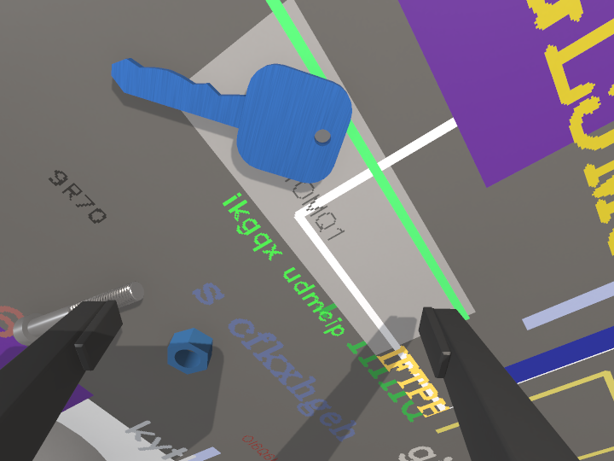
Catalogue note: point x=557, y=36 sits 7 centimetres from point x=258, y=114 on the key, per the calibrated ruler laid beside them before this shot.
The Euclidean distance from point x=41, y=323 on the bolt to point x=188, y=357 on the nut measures 5 centimetres.
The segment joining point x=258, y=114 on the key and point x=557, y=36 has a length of 7 centimetres.
